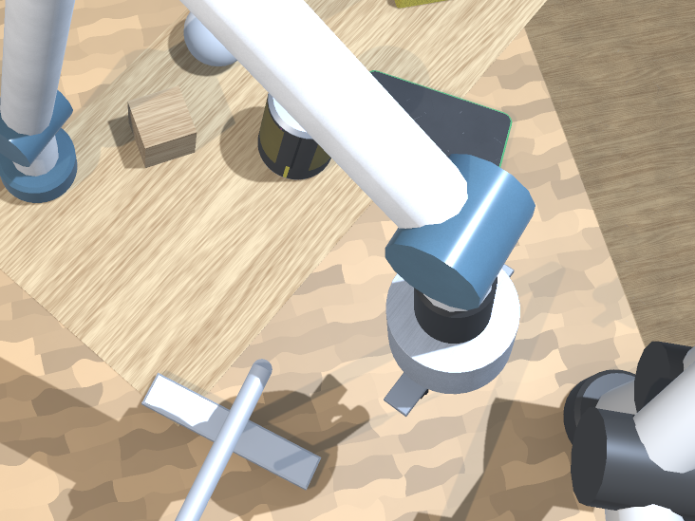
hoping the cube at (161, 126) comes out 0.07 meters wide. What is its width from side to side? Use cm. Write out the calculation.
Distance from the camera: about 99.6 cm
Edge pixels: (133, 135), (190, 117)
Span in pixels = sqrt((190 - 133)^2 + (135 - 117)^2) = 60 px
Focal length: about 1090 px
True span = distance from the camera * span in pixels / focal length = 99.6 * 60 / 1090 = 5.5 cm
